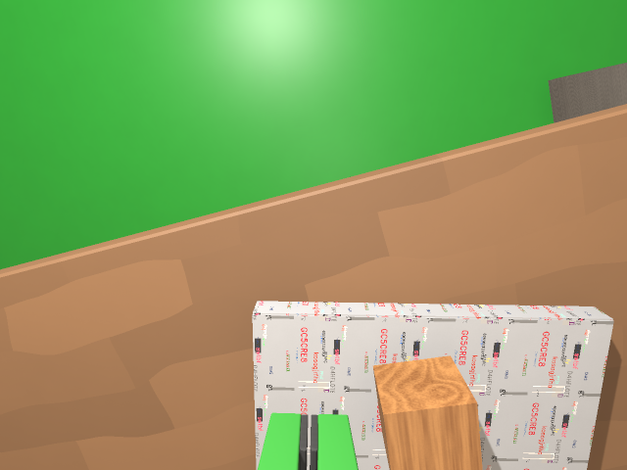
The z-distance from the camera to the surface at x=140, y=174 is 1.07 metres.
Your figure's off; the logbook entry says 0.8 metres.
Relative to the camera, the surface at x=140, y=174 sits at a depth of 0.8 metres.
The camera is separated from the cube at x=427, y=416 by 0.18 metres.
